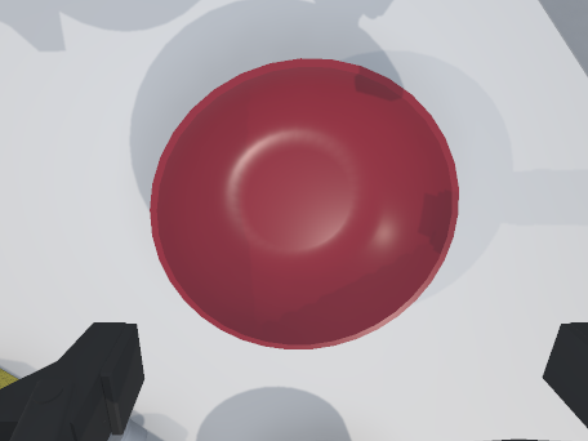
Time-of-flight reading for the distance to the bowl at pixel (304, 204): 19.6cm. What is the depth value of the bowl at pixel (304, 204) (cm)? 19.6
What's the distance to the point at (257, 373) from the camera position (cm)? 23.8
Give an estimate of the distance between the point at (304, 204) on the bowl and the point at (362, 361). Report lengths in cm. 11.6
